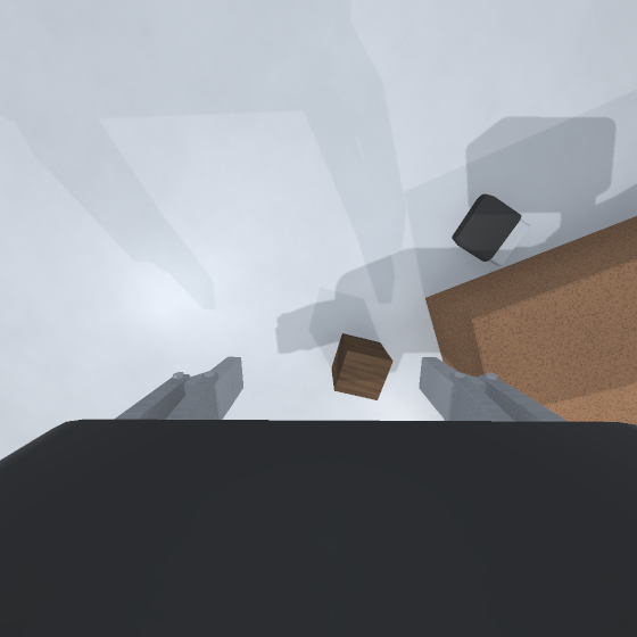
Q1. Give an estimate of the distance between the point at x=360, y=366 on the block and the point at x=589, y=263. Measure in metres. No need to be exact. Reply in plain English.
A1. They're about 0.13 metres apart.

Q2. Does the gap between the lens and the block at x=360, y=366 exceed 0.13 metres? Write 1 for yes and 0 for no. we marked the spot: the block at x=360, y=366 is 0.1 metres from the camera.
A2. 0

